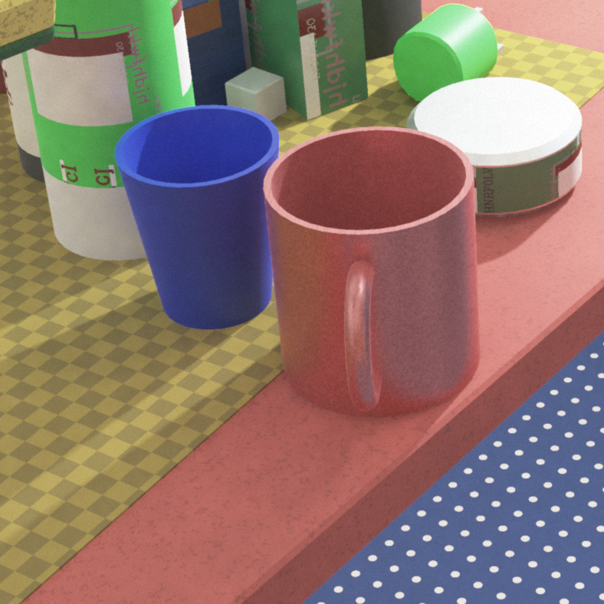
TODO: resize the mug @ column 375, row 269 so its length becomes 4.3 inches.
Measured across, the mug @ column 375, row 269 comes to 3.3 inches.
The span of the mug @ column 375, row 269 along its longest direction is 4.8 inches.
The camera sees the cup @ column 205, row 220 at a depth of 31.5 inches.
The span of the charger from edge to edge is 1.5 inches.
